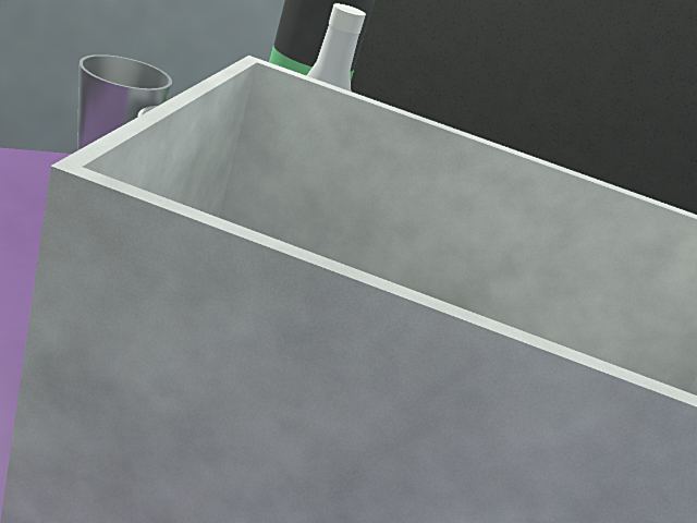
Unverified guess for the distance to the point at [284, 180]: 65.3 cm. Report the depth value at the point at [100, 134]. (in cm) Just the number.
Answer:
80.7
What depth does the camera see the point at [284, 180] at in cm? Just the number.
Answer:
61.4
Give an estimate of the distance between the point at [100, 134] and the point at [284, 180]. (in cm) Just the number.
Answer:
27.6
